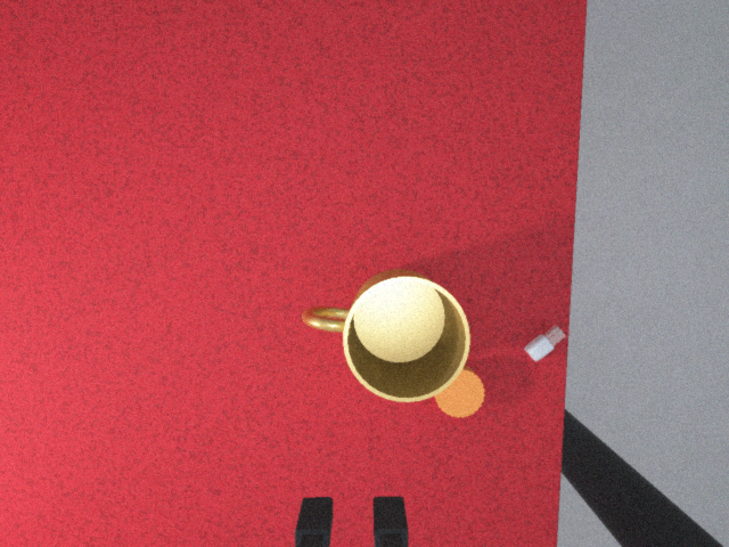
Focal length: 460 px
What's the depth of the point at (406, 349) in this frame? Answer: 43 cm
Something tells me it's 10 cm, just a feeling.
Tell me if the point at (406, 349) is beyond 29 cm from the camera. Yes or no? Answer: yes
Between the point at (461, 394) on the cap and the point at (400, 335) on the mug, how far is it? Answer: 8 cm
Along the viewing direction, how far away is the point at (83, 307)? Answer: 43 cm
